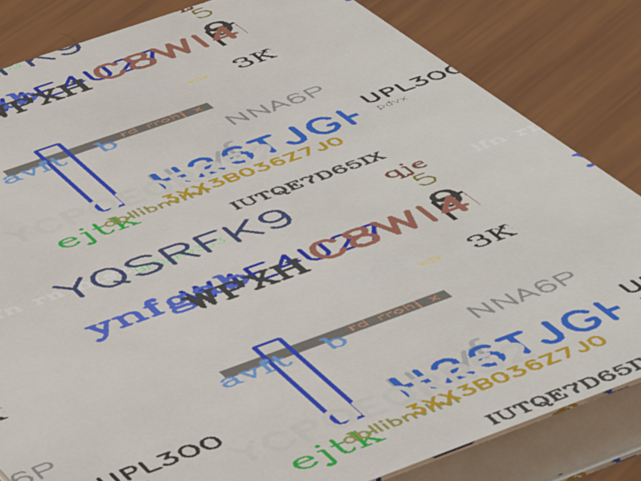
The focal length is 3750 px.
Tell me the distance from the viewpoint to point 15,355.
73.5 cm
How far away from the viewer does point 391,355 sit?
71.5 cm
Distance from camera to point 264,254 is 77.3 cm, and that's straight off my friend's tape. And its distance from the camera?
77.3 cm
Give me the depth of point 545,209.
77.3 cm
